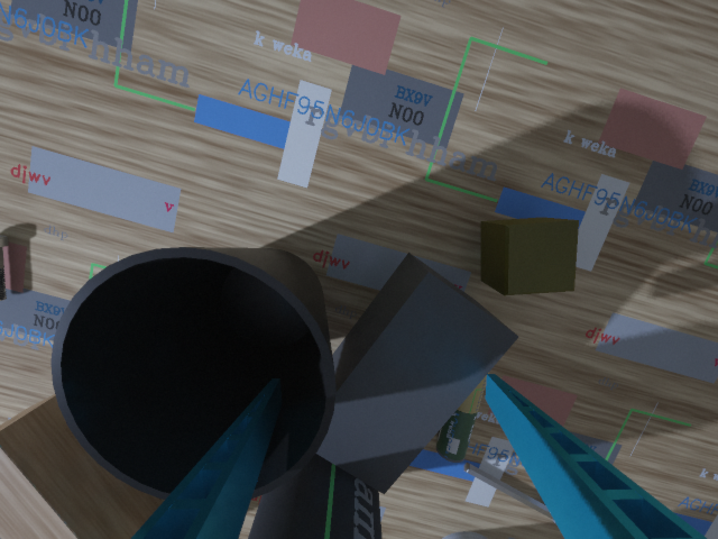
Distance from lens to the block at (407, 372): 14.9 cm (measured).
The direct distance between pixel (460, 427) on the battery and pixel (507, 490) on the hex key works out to 7 cm.
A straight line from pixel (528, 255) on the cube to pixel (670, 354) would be 13.7 cm long.
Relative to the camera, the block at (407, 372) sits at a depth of 14.9 cm.
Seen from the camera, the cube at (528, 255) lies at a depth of 16 cm.
